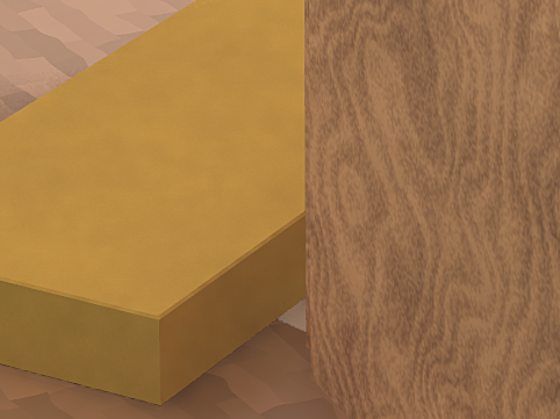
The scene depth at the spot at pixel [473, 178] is 121 cm.
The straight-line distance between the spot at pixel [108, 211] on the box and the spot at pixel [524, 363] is 22.2 cm.
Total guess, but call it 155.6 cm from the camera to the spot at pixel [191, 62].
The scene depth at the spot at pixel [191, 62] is 149.2 cm.
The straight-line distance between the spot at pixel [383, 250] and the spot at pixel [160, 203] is 13 cm.
